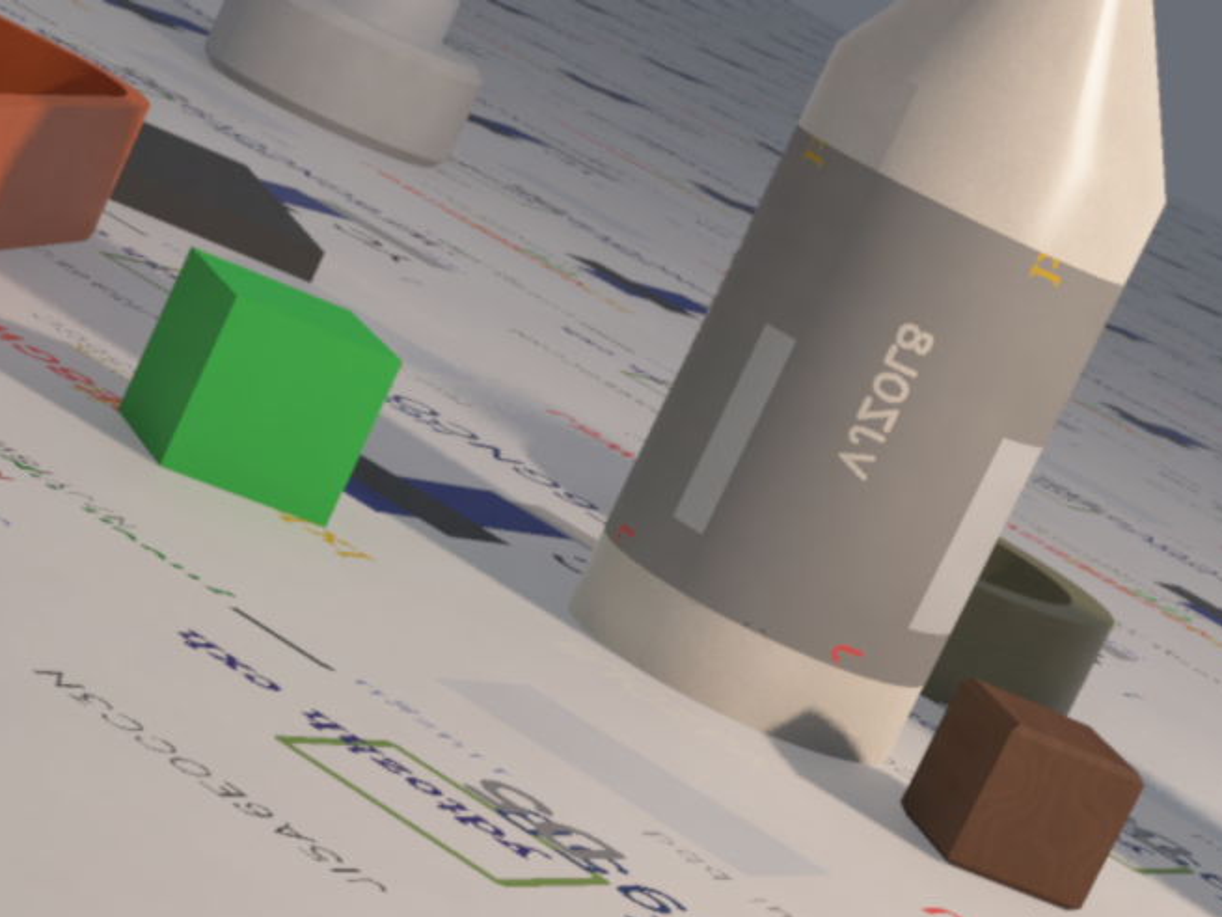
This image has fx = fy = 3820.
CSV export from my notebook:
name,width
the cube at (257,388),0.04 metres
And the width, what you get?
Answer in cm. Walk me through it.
True span ≈ 4.0 cm (from the question)
There's nothing to calculate: the width is 4.0 cm.
